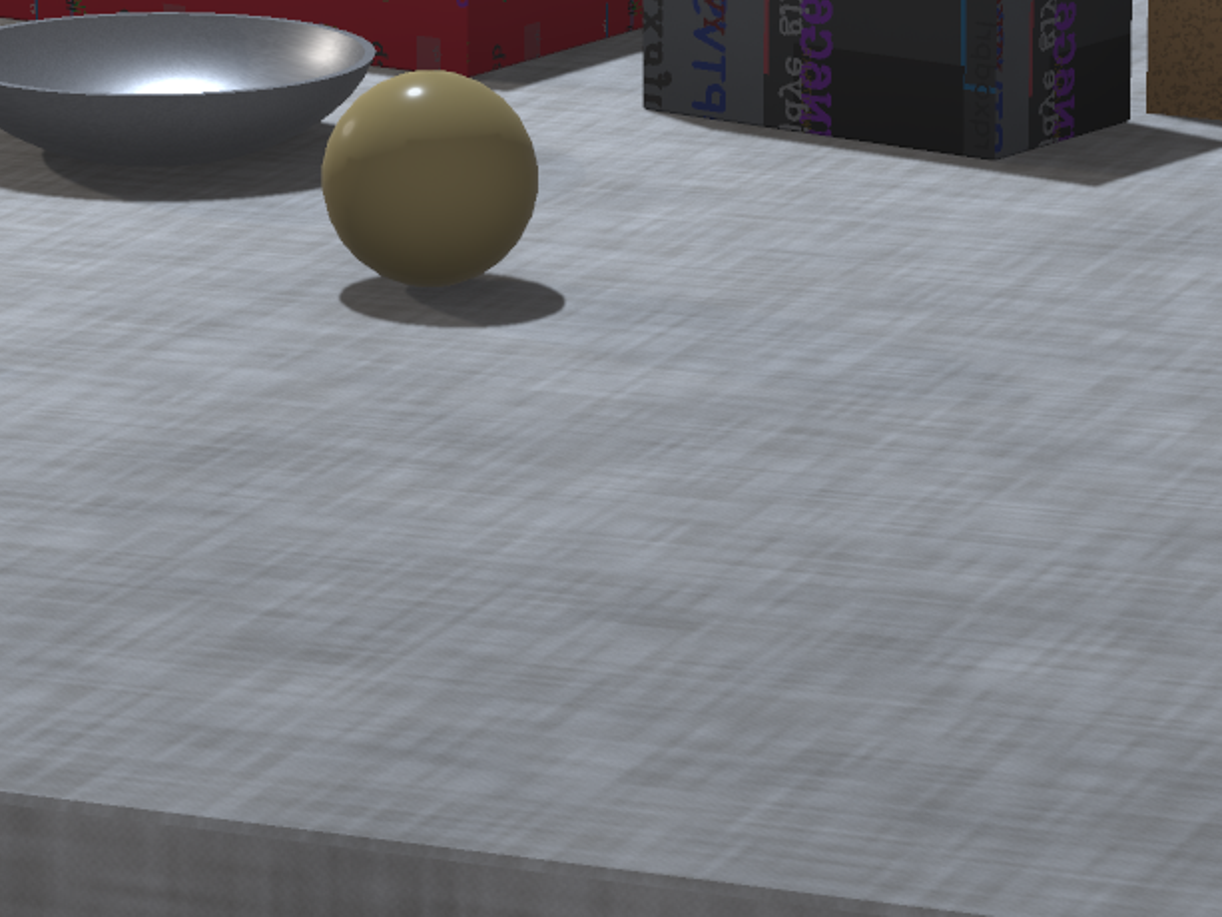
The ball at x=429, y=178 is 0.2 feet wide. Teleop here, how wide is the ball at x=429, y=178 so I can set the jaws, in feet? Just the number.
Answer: 0.2
